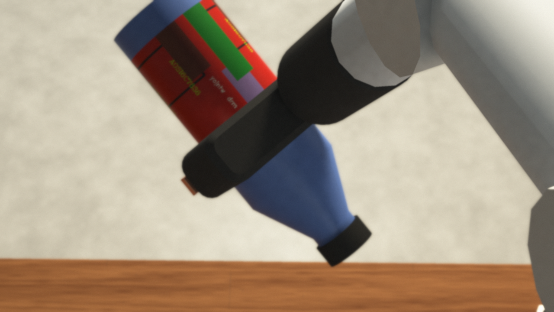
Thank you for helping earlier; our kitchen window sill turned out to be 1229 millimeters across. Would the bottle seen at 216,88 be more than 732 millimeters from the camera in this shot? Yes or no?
no
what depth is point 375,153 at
2007 millimeters
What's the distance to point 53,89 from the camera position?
2104 millimeters
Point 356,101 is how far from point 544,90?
180 millimeters
